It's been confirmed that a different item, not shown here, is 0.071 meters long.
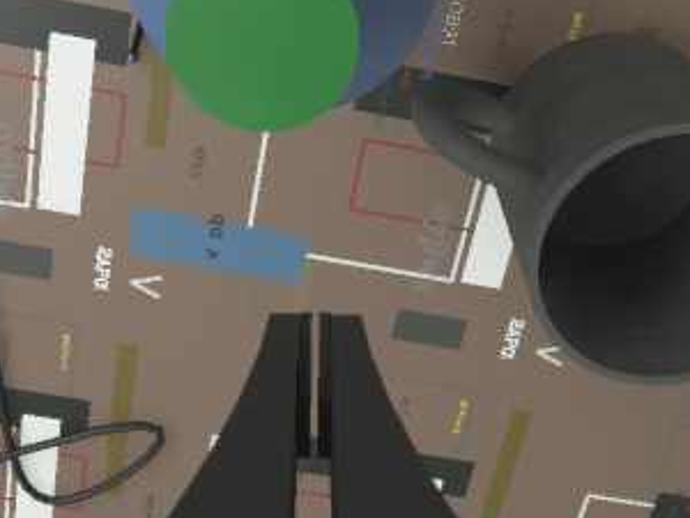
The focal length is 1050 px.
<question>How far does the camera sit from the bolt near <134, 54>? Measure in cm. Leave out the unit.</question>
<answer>35.1</answer>
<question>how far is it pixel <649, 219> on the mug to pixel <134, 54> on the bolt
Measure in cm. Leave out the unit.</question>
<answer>18.9</answer>
